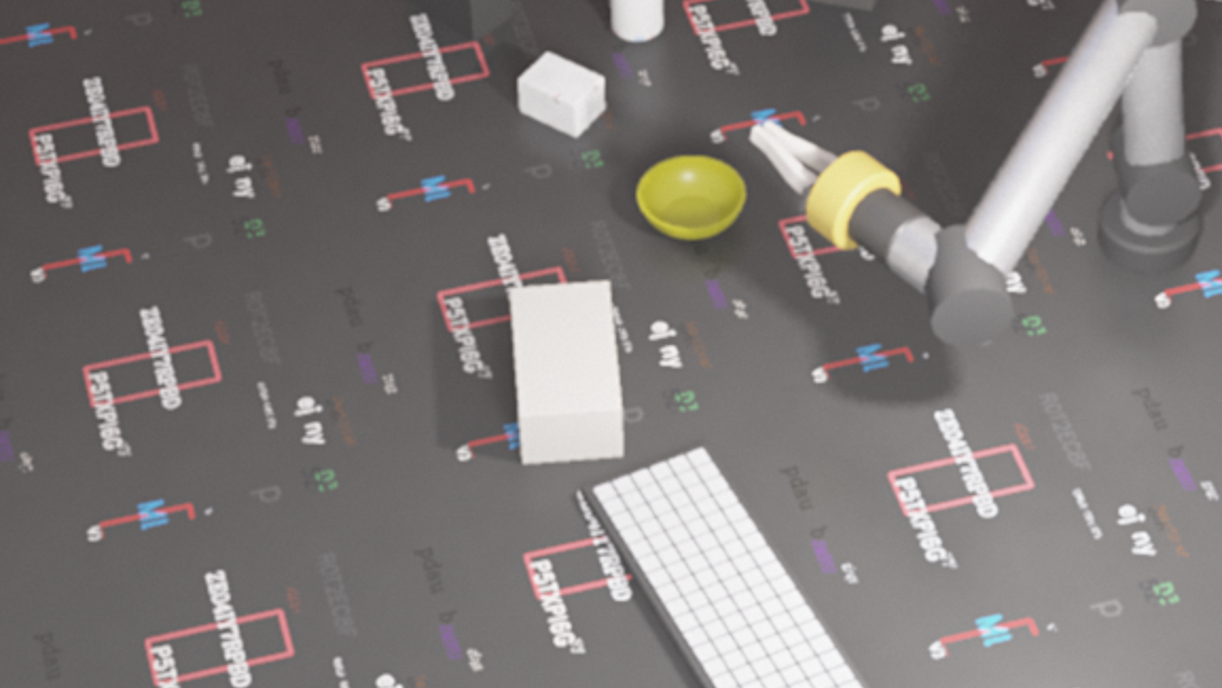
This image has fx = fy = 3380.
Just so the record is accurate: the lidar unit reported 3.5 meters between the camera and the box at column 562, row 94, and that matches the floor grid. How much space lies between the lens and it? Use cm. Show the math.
Distance from the camera ≈ 350.0 cm (as stated)
No estimate is needed, so the answer is 350.0 cm.
